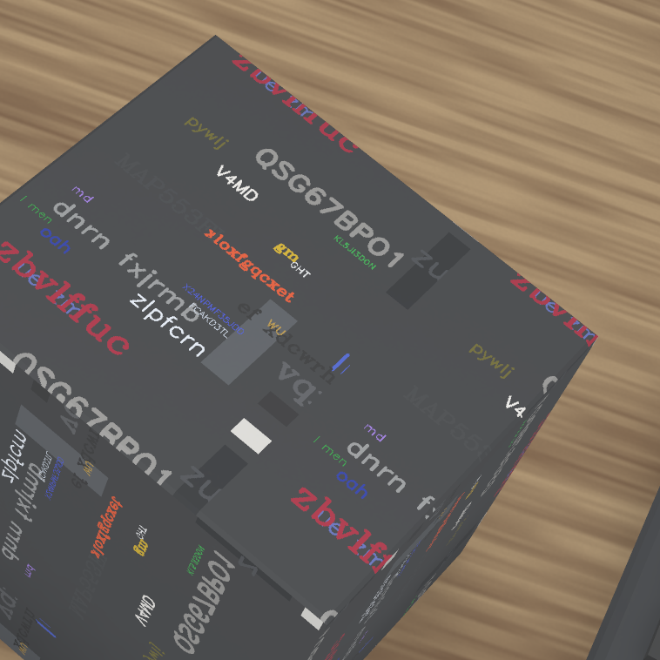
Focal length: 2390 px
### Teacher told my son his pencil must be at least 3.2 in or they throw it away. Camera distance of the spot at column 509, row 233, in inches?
23.3 in

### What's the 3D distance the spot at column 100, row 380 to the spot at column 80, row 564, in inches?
1.7 in

